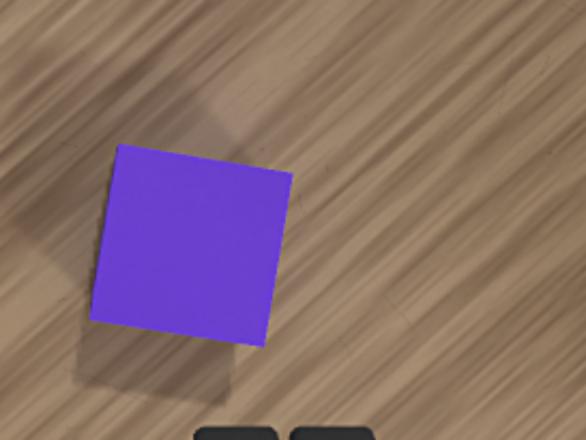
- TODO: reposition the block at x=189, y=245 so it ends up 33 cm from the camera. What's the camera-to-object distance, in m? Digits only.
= 0.239
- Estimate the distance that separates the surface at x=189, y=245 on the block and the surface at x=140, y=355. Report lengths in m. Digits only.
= 0.055
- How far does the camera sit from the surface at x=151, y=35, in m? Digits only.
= 0.277
